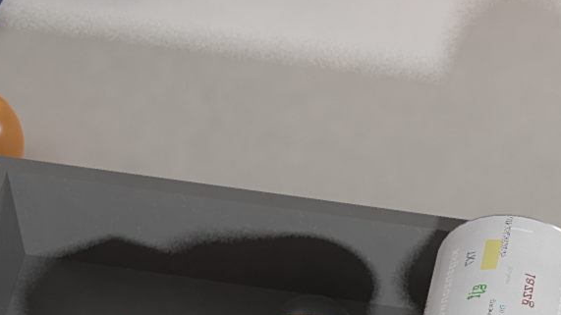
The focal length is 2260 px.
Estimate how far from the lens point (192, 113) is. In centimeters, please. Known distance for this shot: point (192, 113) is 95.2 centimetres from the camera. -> 95.2
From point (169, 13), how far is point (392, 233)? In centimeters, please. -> 18.9
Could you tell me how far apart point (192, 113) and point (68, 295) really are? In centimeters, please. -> 10.4
